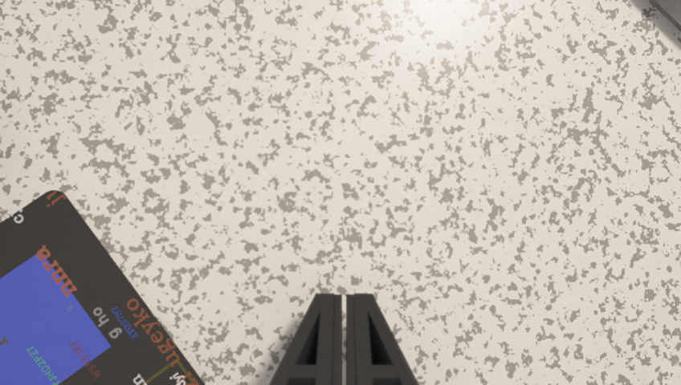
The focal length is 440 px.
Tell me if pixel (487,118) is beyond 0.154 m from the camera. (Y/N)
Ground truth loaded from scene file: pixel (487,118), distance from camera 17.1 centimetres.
Y

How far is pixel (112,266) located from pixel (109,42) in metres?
0.081 m

